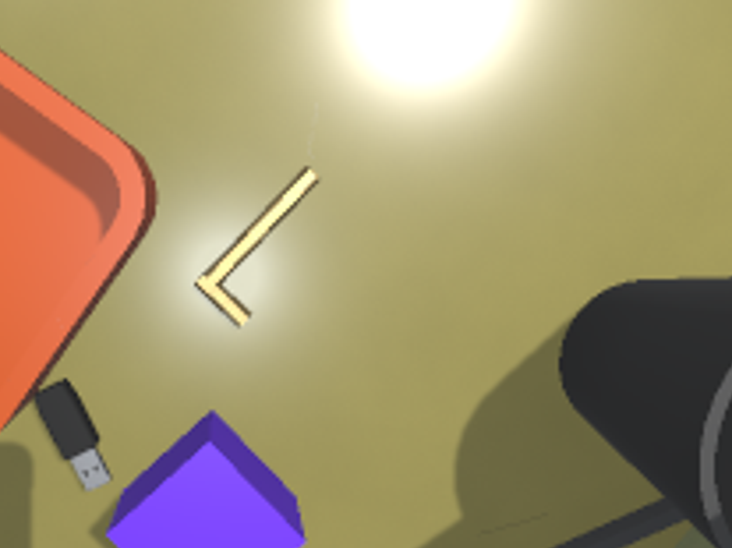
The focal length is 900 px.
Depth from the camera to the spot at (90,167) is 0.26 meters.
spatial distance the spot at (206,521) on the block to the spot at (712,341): 0.132 meters.
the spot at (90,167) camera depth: 0.26 meters.
